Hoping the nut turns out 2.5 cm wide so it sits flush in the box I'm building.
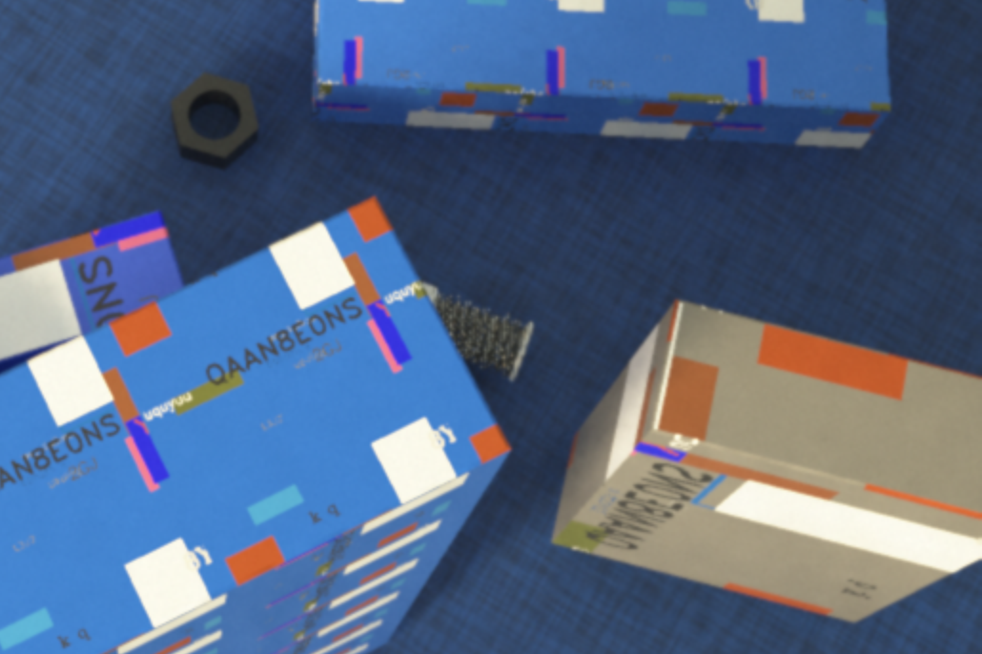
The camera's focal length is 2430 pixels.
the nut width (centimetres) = 2.6
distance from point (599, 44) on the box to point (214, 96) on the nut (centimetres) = 12.4
